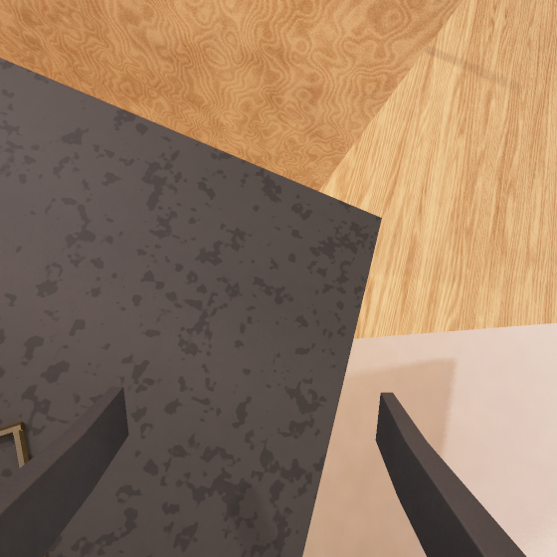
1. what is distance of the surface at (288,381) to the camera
205 mm.
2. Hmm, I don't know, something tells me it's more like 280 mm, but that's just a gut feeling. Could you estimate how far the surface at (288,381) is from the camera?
205 mm.
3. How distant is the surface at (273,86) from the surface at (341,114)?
95 mm.
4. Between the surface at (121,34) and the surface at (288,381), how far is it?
470 mm.
